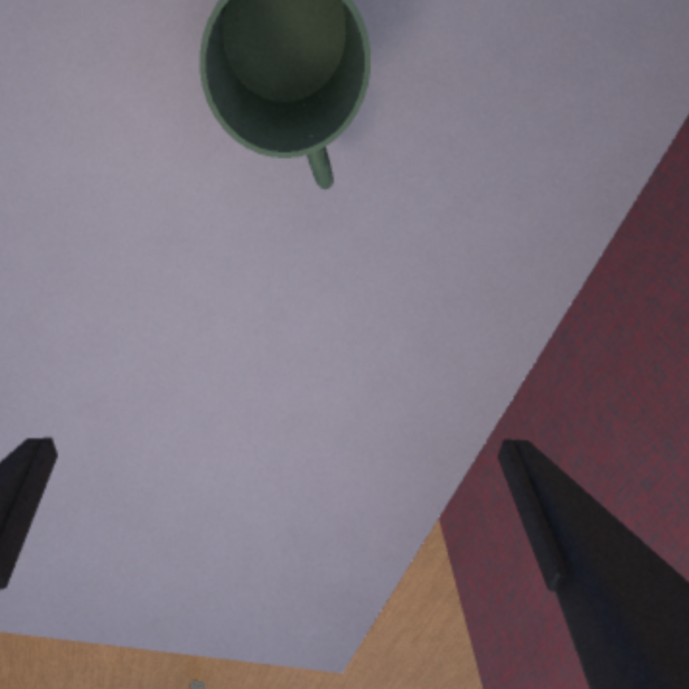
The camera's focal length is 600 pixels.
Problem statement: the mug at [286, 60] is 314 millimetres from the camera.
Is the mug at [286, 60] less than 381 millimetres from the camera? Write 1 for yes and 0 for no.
1
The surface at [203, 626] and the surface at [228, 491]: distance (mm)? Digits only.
213
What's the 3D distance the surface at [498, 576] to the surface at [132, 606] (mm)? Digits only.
443
